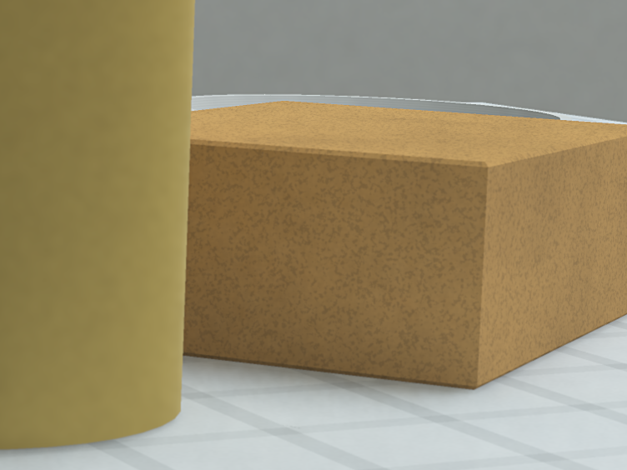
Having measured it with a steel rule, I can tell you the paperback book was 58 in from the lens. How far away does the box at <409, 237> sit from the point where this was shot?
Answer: approx. 15.1 in
